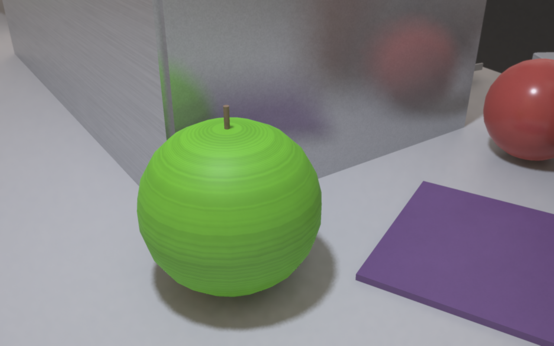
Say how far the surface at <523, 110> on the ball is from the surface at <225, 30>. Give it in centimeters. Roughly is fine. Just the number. 19
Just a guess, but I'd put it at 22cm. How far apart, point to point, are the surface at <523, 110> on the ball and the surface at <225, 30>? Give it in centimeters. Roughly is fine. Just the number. 19
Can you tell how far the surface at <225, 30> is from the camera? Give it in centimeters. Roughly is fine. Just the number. 28
